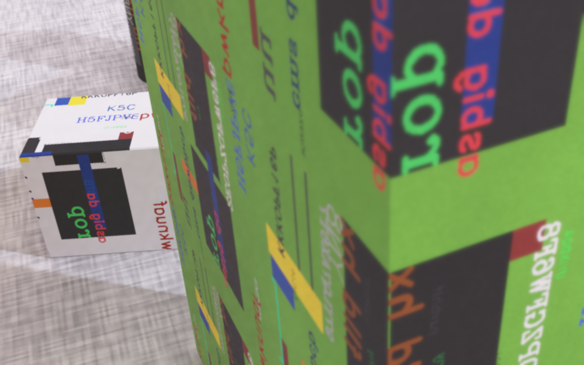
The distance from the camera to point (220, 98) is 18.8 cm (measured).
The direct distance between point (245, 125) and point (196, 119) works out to 5.1 cm.
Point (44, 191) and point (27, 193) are 9 cm apart.
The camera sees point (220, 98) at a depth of 18.8 cm.
